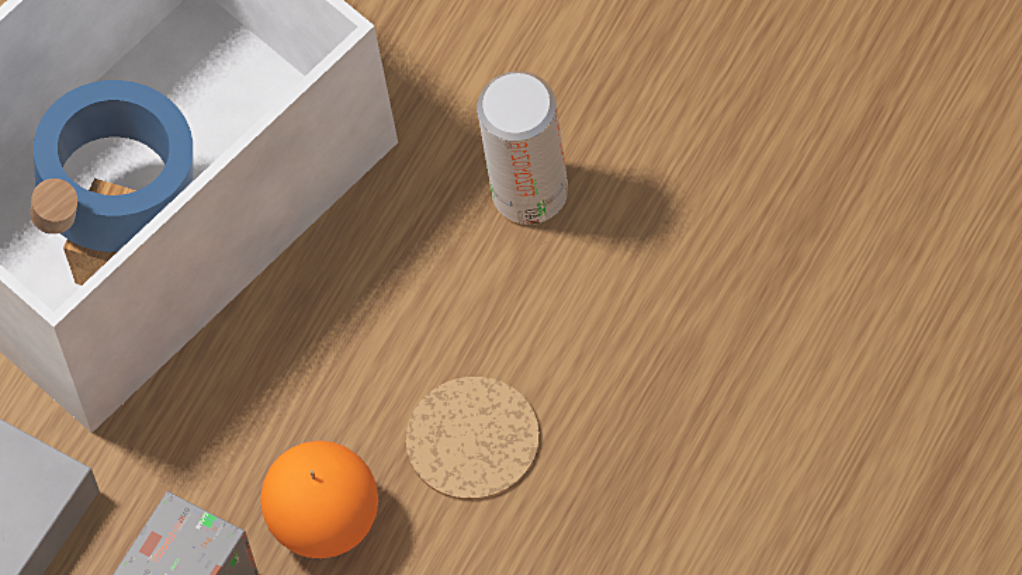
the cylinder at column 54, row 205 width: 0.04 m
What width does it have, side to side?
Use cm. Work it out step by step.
Physical size ≈ 4.0 cm (given)
There's nothing to calculate: the width is 4.0 cm.
